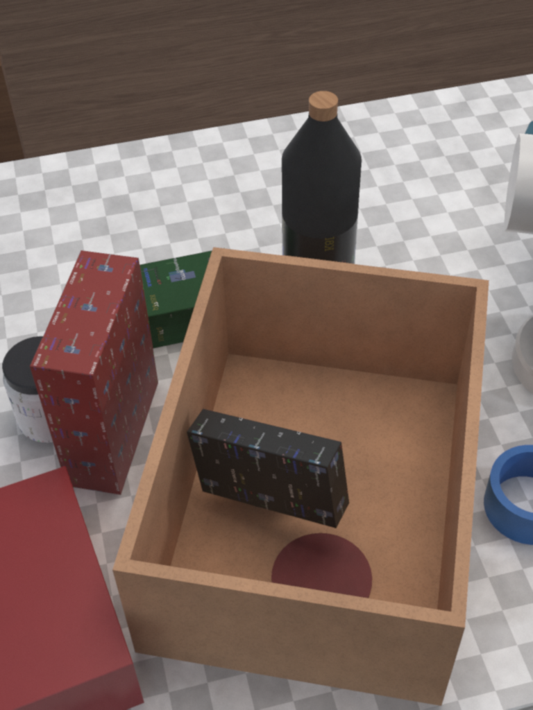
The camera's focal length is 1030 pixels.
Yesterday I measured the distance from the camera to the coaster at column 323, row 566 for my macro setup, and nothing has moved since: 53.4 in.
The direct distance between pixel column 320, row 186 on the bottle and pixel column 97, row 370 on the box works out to 15.9 in.
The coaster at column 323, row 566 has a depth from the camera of 53.4 in.
